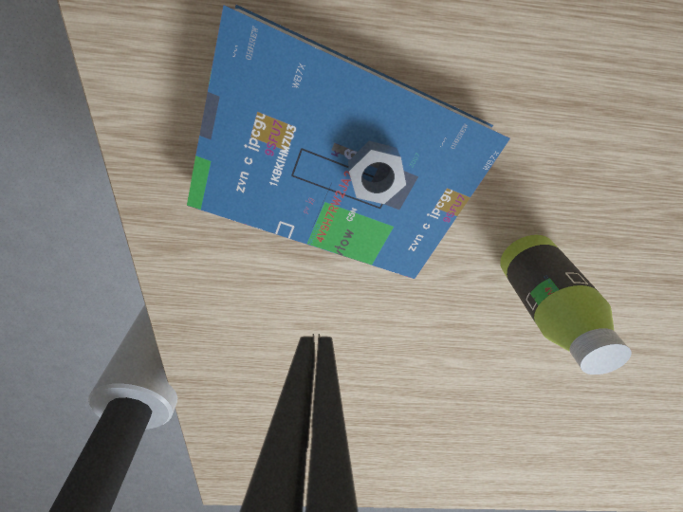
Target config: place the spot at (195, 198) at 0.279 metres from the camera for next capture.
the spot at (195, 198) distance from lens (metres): 0.245
